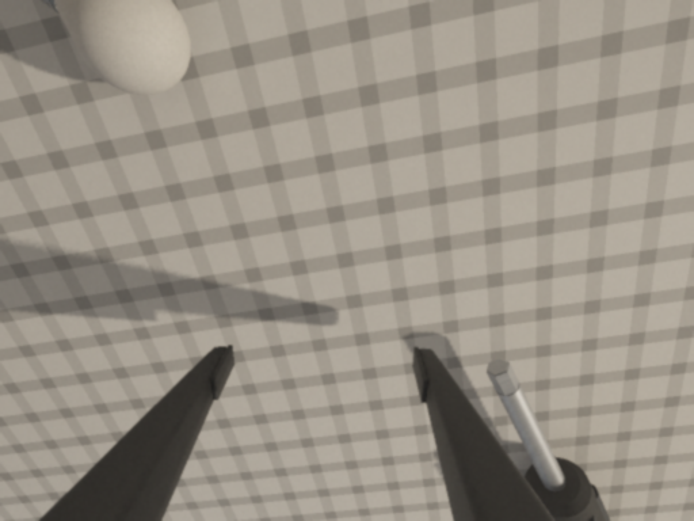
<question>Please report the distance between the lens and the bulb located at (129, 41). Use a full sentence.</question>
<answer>The distance from the camera to the bulb located at (129, 41) is 85 mm.</answer>
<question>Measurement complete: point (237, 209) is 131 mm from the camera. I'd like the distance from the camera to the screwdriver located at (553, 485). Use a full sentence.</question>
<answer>The depth of the screwdriver located at (553, 485) is 154 mm.</answer>
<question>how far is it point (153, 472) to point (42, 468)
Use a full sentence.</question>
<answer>The segment joining point (153, 472) and point (42, 468) has a length of 164 mm.</answer>
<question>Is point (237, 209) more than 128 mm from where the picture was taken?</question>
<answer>Yes</answer>
